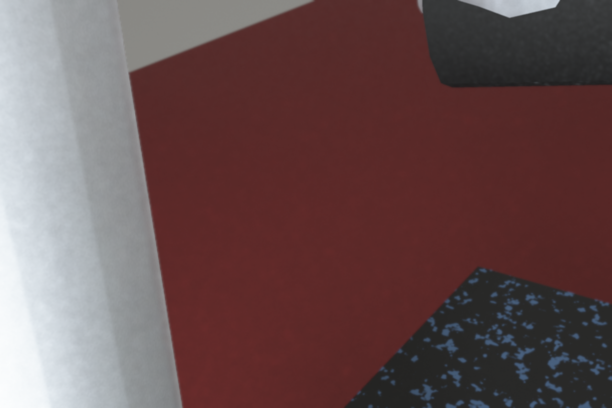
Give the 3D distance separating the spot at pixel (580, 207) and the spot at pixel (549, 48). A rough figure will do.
Around 74 in.

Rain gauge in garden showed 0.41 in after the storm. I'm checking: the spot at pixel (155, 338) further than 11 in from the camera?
Nope

